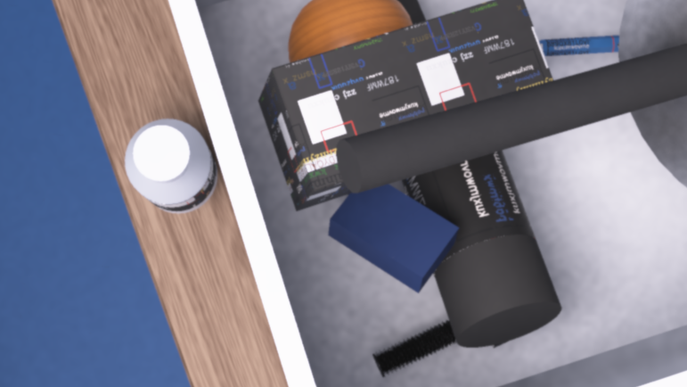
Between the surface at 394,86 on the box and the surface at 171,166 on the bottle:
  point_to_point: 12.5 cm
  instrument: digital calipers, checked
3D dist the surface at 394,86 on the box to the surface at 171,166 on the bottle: 12.5 cm
